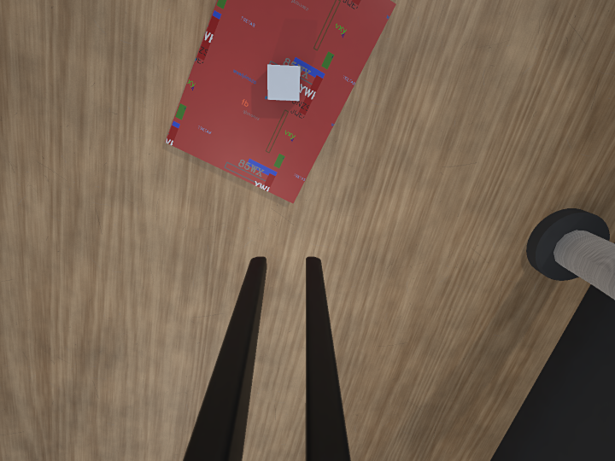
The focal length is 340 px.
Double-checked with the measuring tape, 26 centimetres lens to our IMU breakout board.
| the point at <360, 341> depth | 46.9 centimetres |
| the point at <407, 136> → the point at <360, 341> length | 27.5 centimetres |
